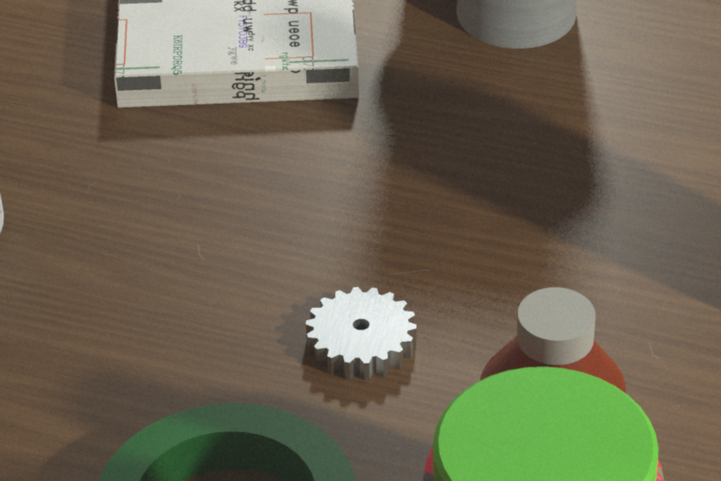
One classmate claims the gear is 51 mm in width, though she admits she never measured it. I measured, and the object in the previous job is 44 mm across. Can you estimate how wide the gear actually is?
I'd estimate 50 mm.

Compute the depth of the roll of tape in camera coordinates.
Looks like 965 mm.

